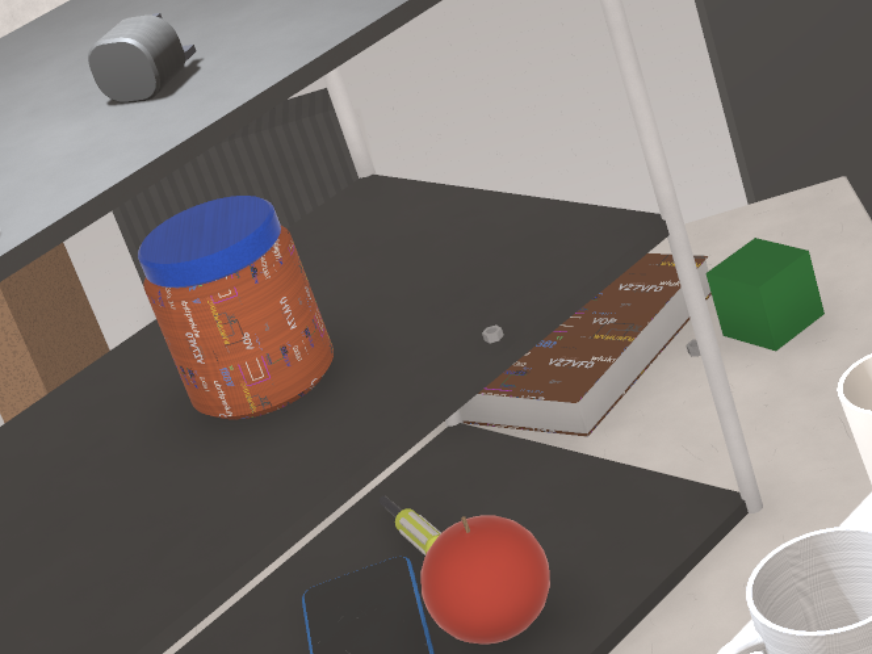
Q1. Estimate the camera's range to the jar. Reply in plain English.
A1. About 108.3 cm.

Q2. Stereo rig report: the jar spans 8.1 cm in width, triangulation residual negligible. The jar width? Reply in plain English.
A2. 8.1 cm

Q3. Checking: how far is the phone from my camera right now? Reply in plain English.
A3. 124.1 cm.

